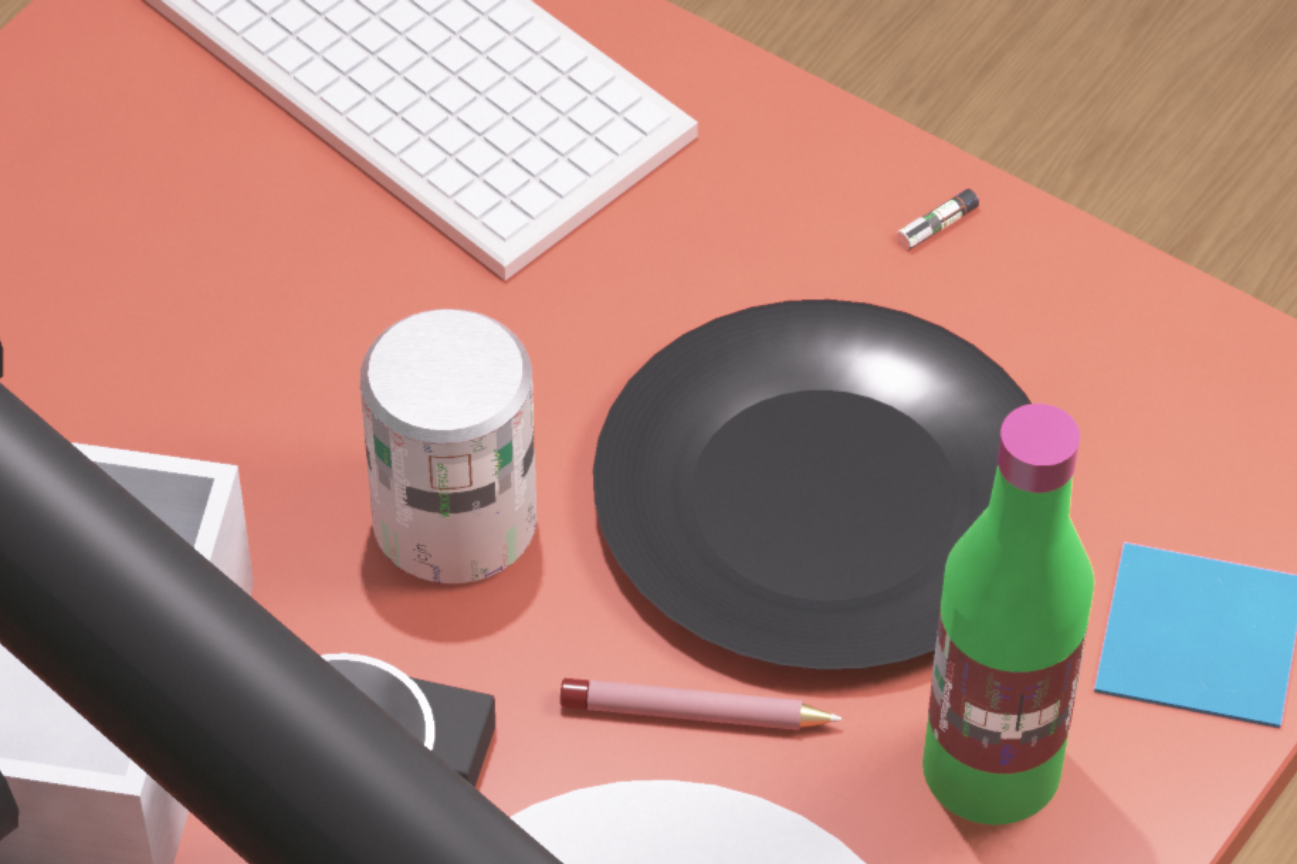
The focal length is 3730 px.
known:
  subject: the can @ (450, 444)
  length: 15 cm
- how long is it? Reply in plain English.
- The overall length of the can @ (450, 444) works out to 15 cm.
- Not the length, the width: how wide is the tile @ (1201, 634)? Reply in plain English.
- The width of the tile @ (1201, 634) is 10 cm.
